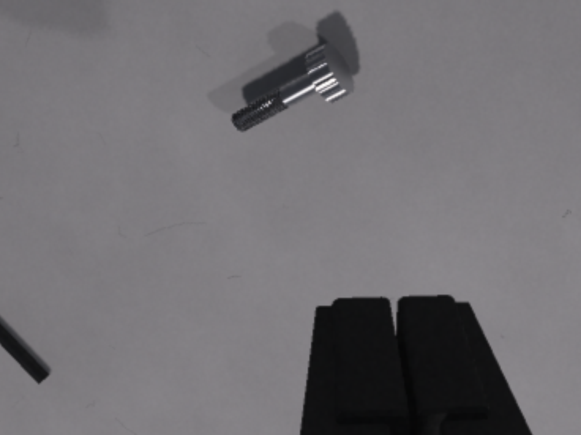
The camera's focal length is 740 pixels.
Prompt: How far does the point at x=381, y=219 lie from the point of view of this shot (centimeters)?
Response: 20.9 cm.

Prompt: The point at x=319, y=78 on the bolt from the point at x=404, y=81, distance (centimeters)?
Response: 2.4 cm.

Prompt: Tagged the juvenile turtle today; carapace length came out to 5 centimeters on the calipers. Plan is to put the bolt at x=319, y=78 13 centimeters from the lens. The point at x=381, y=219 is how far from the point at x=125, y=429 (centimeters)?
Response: 13 cm.

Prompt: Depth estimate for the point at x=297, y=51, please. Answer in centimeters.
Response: 19.7 cm.

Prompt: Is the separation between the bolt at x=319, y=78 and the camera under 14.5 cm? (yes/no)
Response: No.

